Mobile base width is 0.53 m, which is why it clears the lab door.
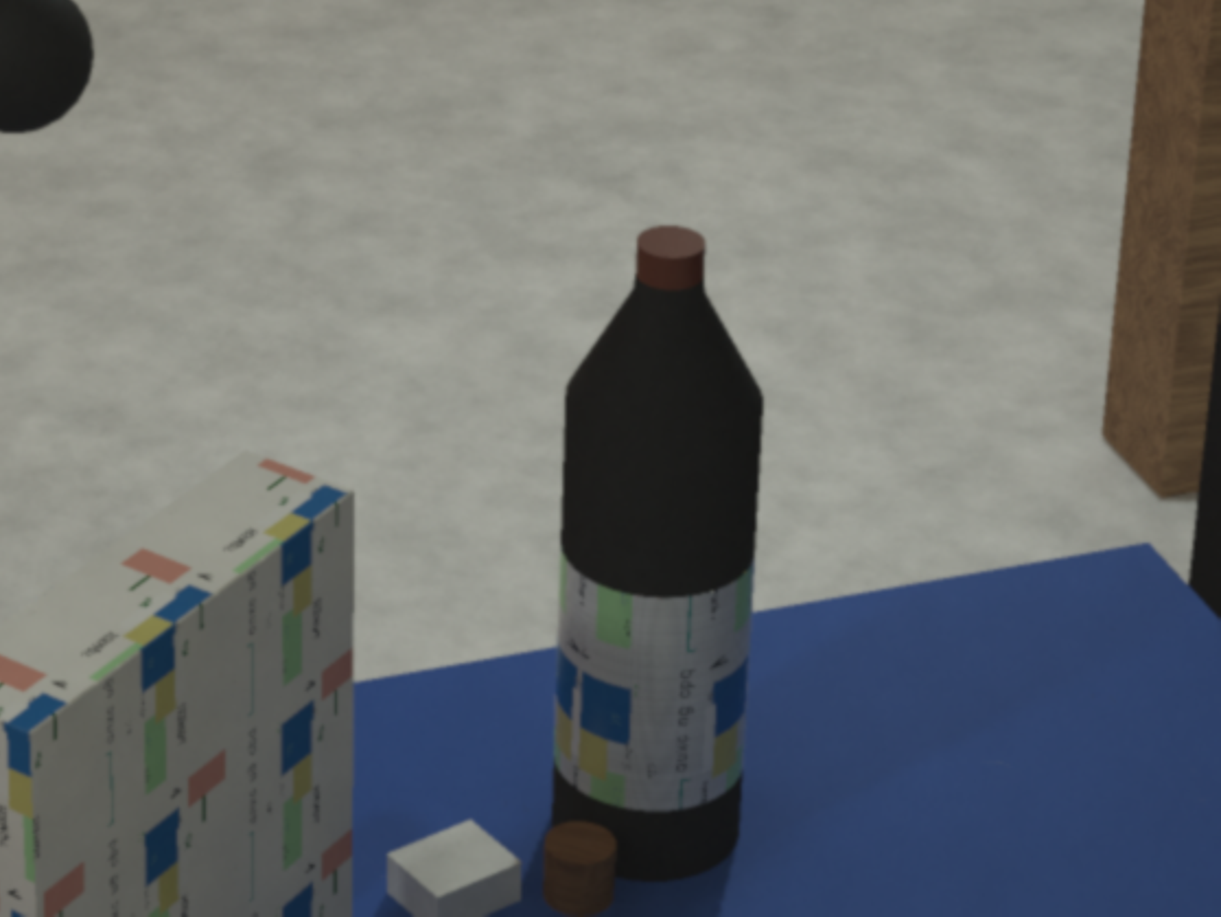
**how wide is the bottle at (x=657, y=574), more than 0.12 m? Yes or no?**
No

